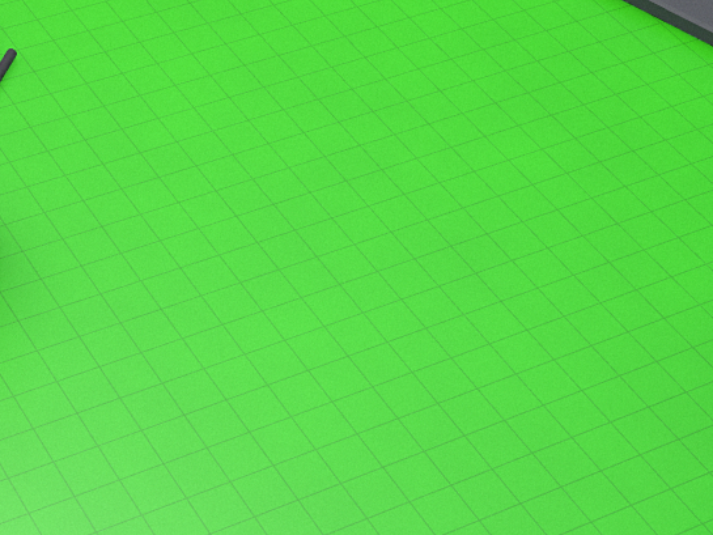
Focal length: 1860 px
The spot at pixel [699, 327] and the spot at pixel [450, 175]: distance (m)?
0.155 m
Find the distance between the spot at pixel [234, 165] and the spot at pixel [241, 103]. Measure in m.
0.053 m
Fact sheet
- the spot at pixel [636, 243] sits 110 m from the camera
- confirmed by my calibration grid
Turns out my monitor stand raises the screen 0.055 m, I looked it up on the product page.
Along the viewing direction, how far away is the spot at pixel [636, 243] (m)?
It looks closer to 0.975 m, so I'd double-check that 110 m.
